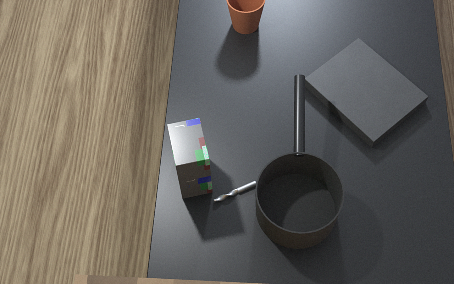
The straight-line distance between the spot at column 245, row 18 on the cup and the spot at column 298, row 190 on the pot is 417 mm.
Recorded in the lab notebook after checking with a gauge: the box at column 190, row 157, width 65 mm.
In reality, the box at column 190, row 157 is 65 mm wide.
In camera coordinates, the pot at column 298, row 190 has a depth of 1327 mm.
